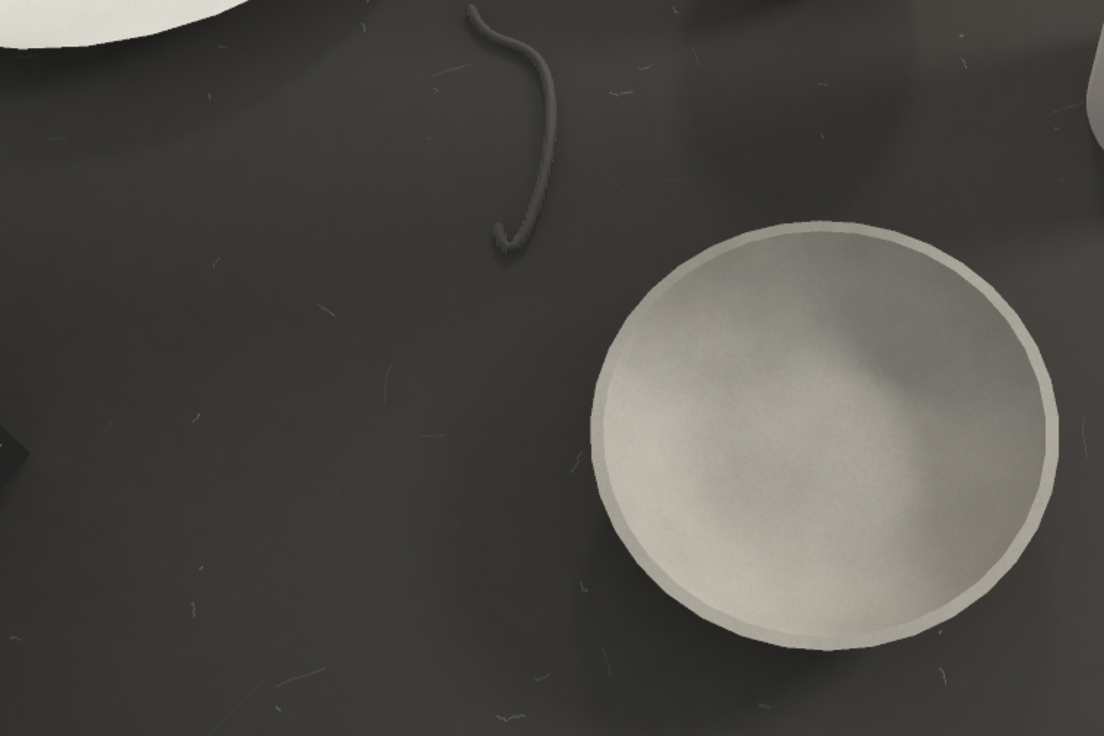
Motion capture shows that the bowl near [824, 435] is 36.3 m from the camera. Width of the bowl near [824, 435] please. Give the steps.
36.3 m can't be right, so I'll go by the picture.
Distance from the camera ~ 36.3 cm
Opposite edges: (592, 435), (1058, 435)
Apparent size = 1058 - 592 = 466 px
Focal length ~ 1580 px
Real size = distance from the camera * apparent size / focal length = 36.3 * 466 / 1580 = 10.7 cm
